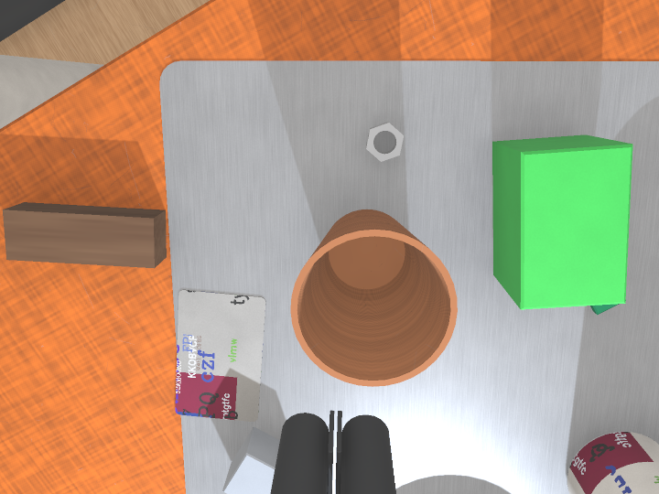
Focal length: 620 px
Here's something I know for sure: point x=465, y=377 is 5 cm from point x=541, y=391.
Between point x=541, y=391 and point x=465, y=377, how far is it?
5 cm.
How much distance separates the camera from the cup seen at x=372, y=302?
36 cm.
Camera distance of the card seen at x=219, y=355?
40 cm.
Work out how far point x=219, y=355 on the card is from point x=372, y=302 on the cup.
11 cm.
